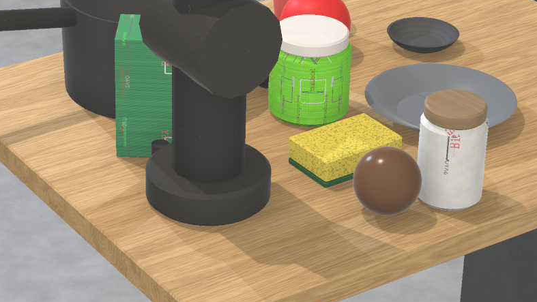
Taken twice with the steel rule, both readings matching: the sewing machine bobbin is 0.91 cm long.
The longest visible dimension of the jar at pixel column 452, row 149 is 12 cm.
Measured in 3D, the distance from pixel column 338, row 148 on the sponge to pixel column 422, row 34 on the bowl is 35 cm.
